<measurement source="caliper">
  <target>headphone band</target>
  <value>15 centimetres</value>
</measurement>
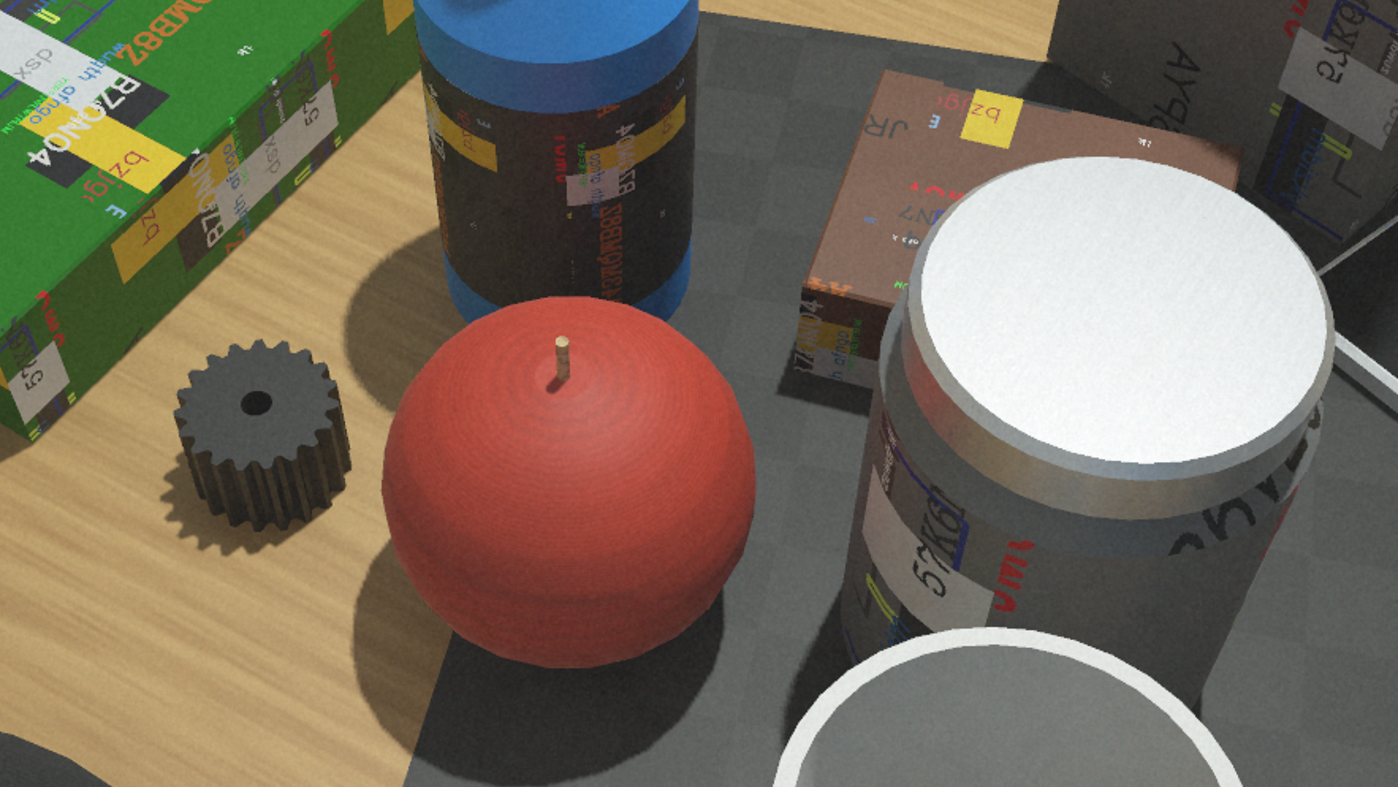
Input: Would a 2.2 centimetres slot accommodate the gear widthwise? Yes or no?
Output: no
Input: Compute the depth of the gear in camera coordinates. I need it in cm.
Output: 42.8
